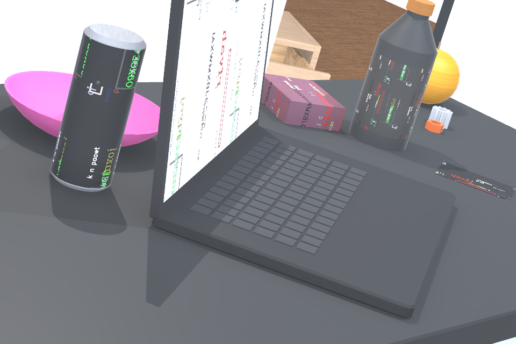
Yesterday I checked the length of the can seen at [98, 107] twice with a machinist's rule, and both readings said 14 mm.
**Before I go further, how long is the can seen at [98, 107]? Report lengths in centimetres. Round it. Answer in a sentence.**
About 14 cm, going by the photo. Is 14 mm a typo?

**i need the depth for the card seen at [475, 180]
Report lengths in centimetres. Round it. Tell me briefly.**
Approximately 144 cm.

